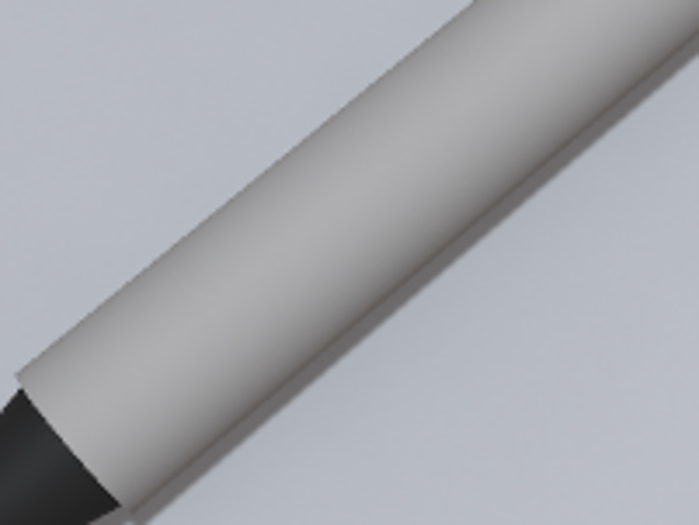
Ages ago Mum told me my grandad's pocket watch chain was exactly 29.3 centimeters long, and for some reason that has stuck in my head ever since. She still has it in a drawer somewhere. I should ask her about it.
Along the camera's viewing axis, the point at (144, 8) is 19.8 centimeters out.
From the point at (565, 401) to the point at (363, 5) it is 4.6 centimeters.
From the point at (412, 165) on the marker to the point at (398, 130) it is 0.3 centimeters.
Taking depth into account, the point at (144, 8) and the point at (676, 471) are 7.1 centimeters apart.
